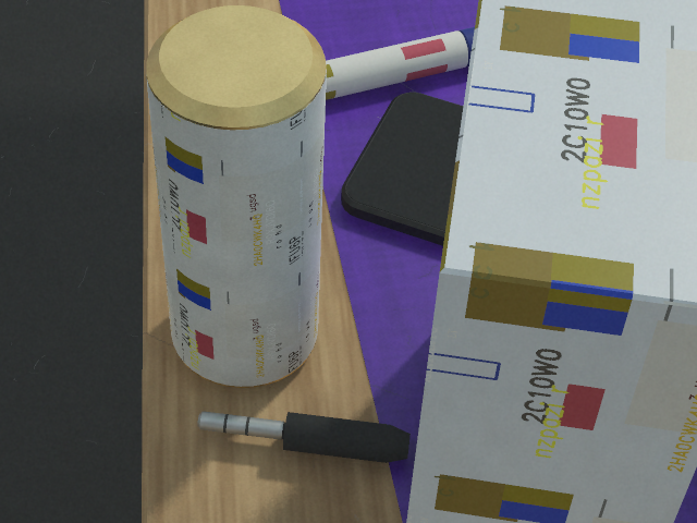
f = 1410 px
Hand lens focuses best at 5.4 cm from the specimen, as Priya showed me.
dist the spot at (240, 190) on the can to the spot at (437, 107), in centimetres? about 18.5 cm
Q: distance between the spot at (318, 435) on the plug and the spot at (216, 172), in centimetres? about 10.7 cm
